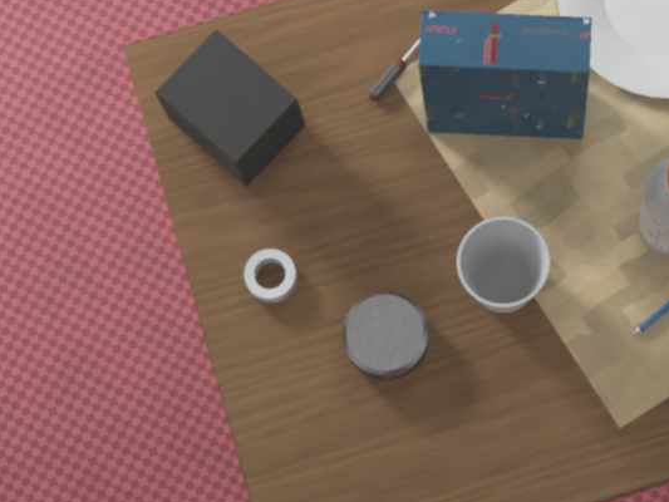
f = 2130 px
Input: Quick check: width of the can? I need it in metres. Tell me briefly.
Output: Something like 0.08 m.
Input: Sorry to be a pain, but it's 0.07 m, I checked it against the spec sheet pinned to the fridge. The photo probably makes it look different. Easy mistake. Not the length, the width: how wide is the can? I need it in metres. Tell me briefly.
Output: From what you told me, 0.07 m.
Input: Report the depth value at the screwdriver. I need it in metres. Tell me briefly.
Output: 1.82 m.
